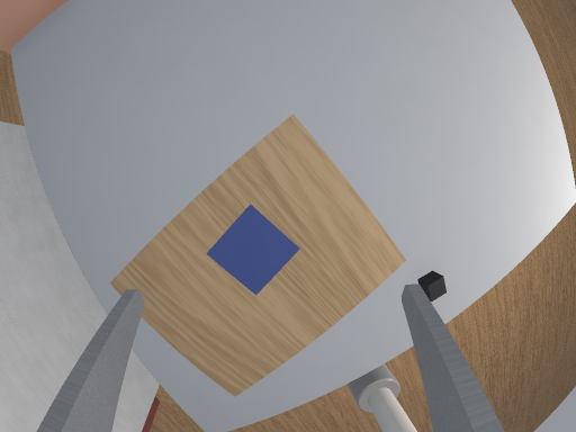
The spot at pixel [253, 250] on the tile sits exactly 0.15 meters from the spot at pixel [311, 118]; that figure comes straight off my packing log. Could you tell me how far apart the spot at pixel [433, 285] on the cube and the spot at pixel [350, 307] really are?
About 0.104 meters
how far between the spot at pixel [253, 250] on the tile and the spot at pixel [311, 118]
0.15 meters
